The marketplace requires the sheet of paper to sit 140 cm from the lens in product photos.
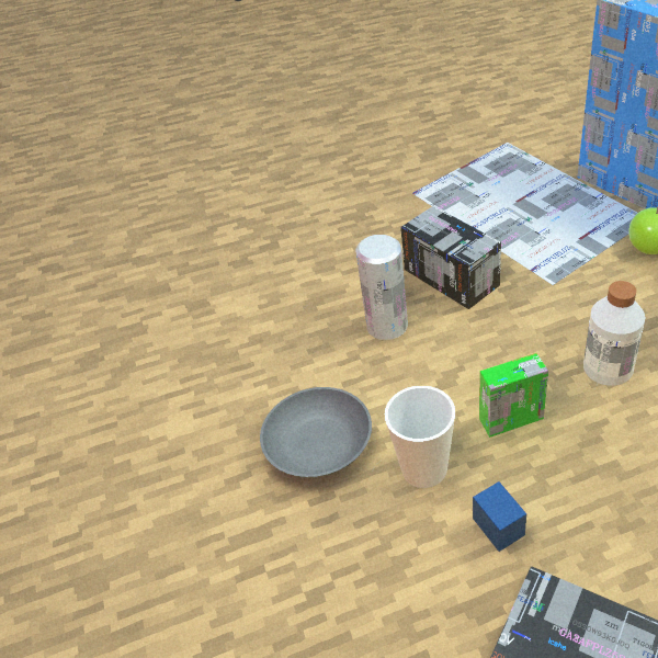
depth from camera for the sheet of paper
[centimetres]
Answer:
114.7 cm.
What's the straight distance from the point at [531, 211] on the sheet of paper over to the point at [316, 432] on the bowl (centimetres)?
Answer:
49.5 cm.
